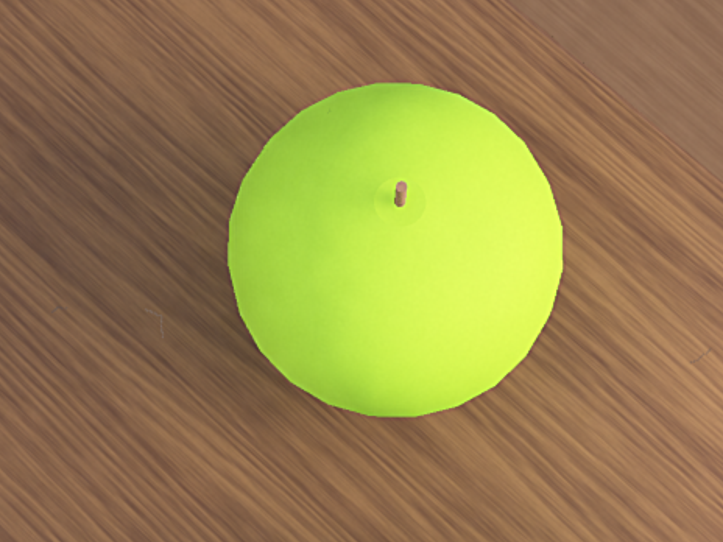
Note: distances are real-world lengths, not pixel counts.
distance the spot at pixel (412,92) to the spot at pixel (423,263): 4.5 cm
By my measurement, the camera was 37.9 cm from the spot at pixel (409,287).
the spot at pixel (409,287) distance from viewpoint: 37.9 cm
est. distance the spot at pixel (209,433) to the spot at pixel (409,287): 8.6 cm
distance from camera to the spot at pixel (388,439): 44 cm
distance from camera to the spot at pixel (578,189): 45.9 cm
